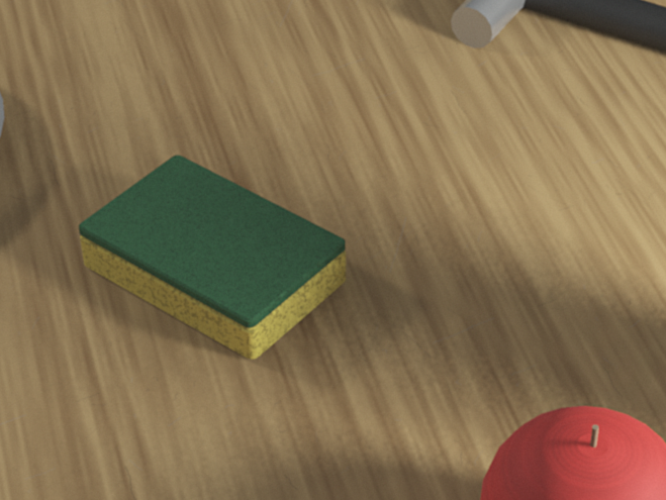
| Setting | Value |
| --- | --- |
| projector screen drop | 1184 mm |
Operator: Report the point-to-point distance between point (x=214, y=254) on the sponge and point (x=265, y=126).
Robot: ~140 mm
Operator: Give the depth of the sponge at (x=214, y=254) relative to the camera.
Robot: ~805 mm
